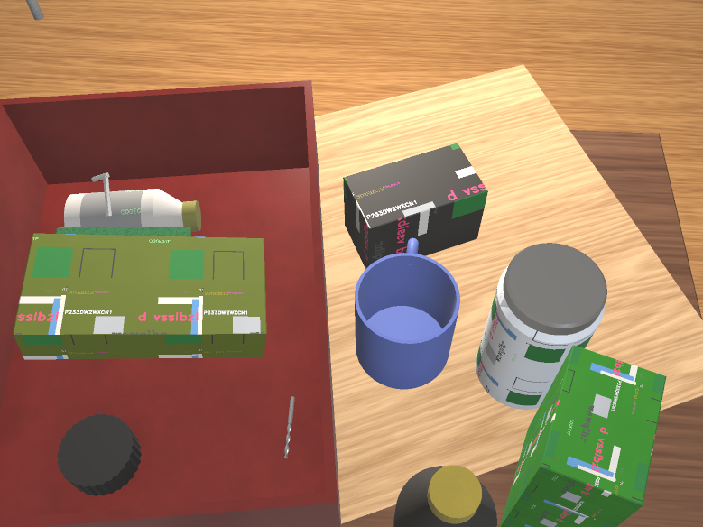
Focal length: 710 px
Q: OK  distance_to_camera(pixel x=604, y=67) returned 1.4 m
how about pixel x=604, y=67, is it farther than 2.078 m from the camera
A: no
